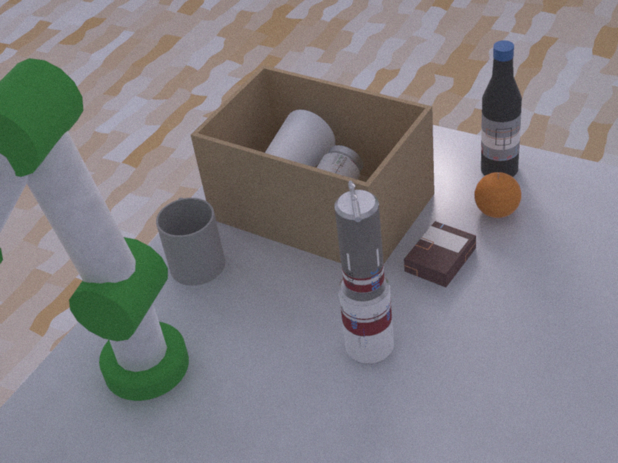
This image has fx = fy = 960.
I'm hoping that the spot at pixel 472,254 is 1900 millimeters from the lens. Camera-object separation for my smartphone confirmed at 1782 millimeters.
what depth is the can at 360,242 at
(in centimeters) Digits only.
115.3
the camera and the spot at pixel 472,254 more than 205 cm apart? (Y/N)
N
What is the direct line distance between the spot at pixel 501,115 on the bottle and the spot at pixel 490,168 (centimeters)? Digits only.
10.8
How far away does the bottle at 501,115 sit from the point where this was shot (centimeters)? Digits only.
145
